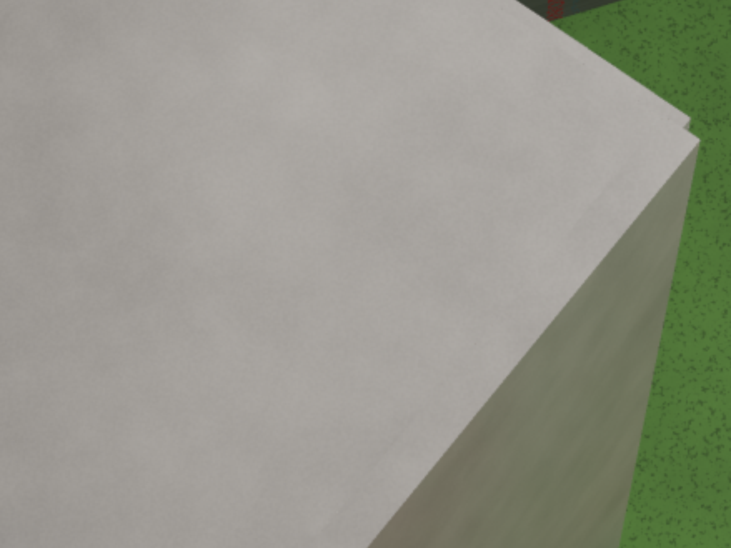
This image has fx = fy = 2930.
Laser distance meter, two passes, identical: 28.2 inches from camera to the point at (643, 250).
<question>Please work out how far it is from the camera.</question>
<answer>28.2 inches</answer>
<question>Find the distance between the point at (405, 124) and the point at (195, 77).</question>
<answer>approximately 2 inches</answer>
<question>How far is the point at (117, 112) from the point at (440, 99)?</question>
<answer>approximately 3 inches</answer>
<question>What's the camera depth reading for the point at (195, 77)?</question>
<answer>approximately 27.7 inches</answer>
